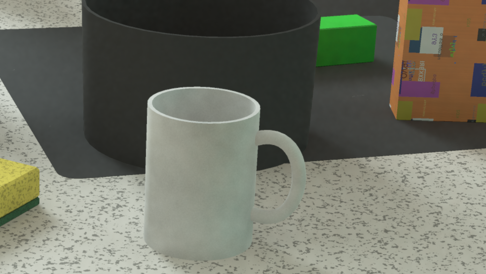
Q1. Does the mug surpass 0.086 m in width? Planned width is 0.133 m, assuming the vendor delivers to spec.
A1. Yes.

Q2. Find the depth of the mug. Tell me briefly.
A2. The camera is separated from the mug by 0.974 m.

